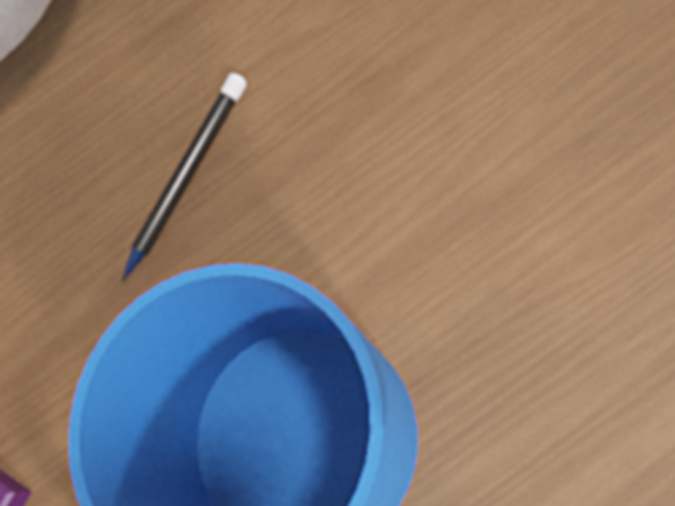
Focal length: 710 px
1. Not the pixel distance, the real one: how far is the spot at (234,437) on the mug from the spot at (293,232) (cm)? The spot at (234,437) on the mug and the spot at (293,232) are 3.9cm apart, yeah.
3.9cm
